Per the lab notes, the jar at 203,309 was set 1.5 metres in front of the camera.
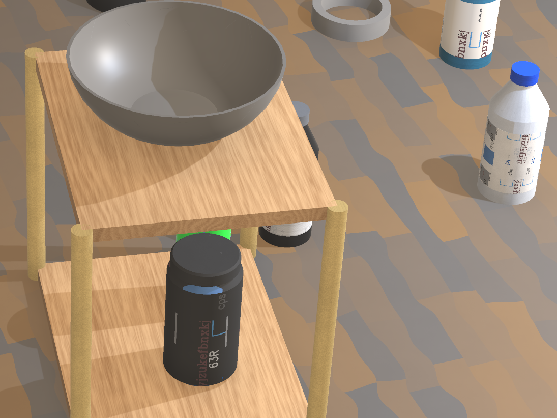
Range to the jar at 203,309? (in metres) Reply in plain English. The camera is separated from the jar at 203,309 by 1.5 metres.
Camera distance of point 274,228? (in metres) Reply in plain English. Along the camera's viewing axis, point 274,228 is 1.71 metres out.
